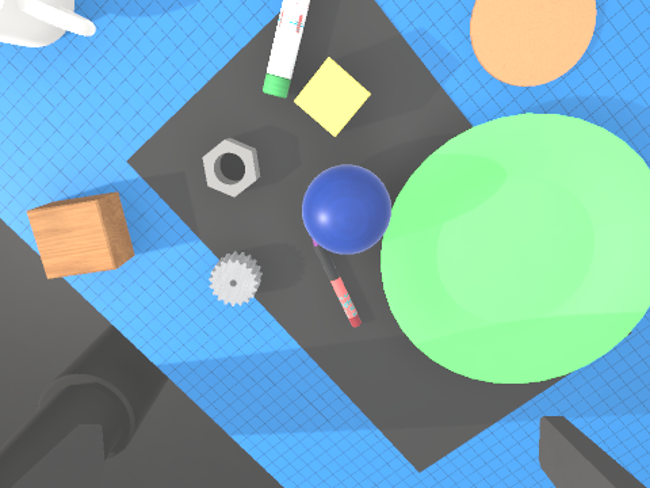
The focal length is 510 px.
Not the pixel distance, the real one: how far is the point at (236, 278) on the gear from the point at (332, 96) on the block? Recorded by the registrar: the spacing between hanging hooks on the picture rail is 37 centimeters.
16.1 centimeters

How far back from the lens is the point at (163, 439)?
132.8 centimeters

